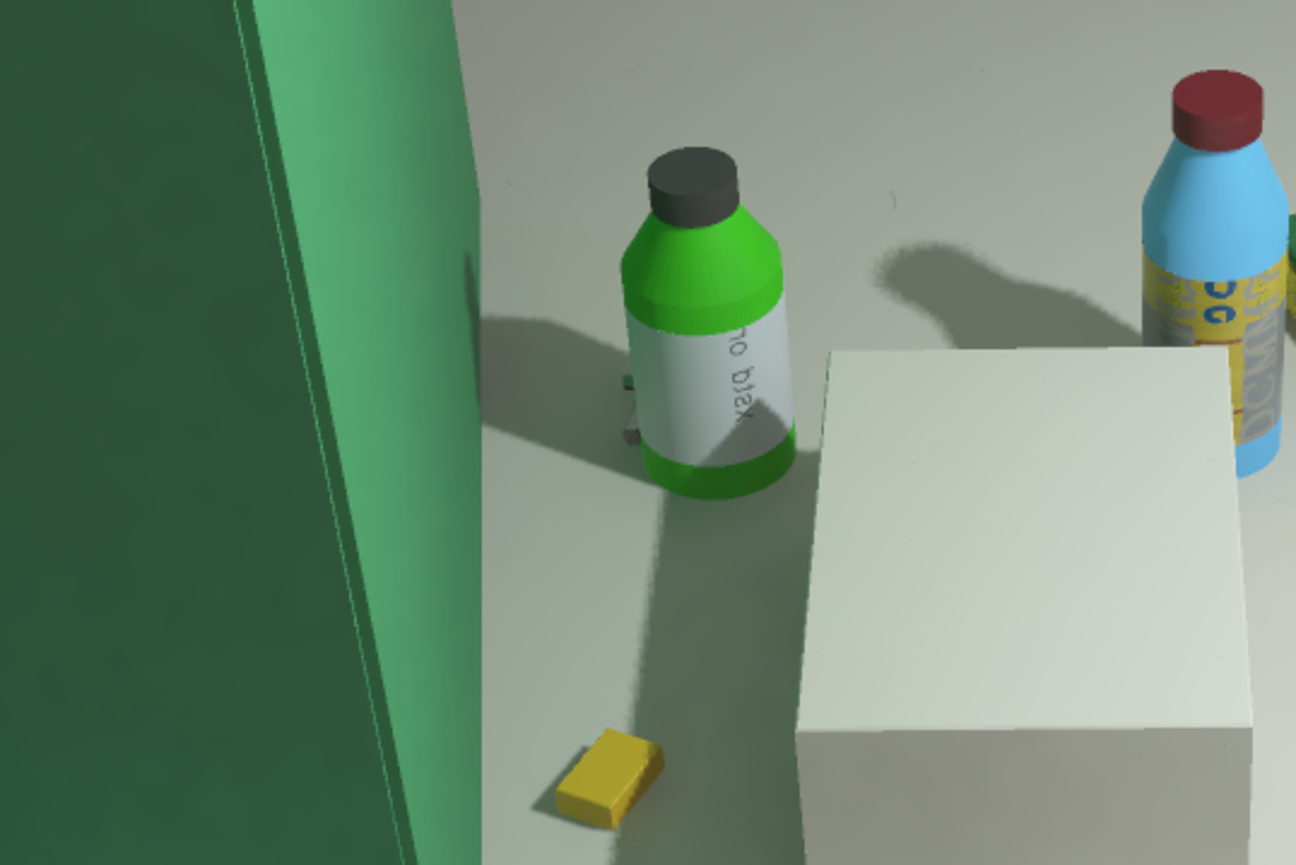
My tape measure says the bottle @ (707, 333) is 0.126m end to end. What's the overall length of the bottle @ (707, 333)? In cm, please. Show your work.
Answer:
Real size ≈ 12.6 cm (from the question)
There's nothing to calculate: the length is 12.6 cm.
